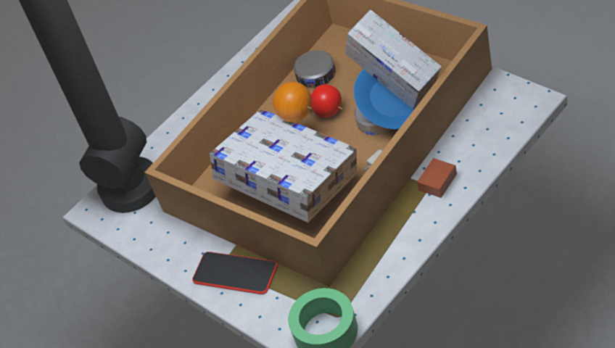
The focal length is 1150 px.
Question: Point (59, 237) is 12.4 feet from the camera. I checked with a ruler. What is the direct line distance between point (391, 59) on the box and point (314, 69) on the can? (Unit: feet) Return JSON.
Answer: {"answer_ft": 1}

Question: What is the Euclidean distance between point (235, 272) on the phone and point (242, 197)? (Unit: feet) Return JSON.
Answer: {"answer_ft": 0.7}

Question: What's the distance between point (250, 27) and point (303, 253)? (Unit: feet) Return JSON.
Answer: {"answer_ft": 6.6}

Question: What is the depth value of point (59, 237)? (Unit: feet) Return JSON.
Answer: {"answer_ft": 12.4}

